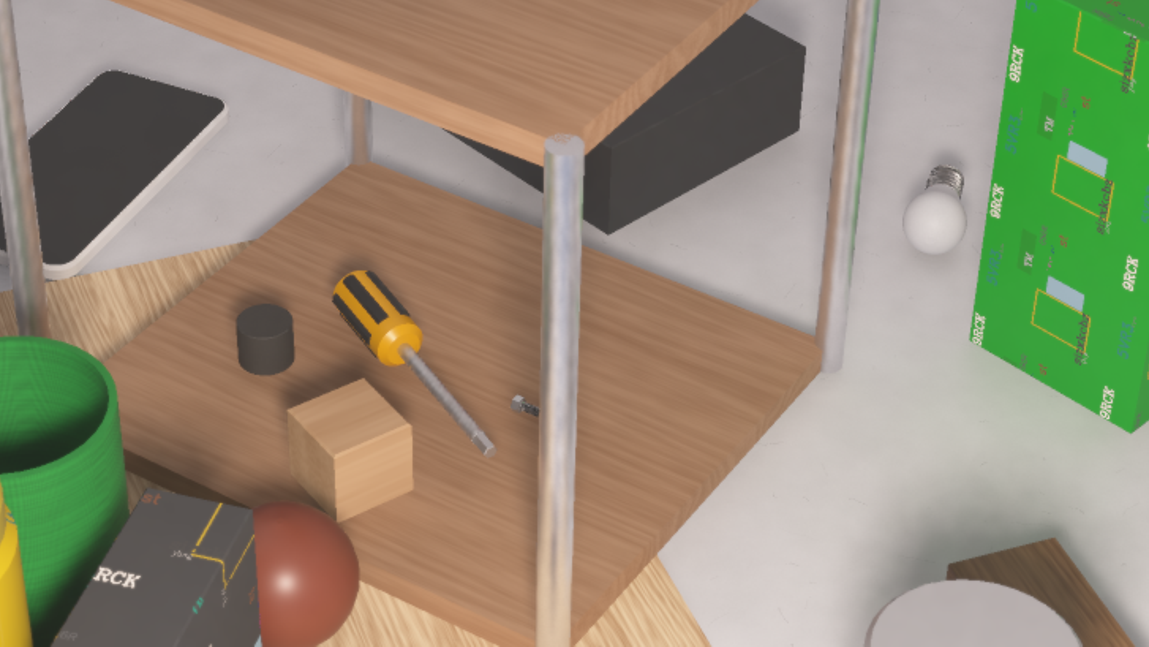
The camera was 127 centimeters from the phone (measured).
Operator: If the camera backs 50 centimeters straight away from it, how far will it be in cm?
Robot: 177 centimeters
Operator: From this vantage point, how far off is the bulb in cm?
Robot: 122.8 centimeters
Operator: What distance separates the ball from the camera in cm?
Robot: 99.8 centimeters
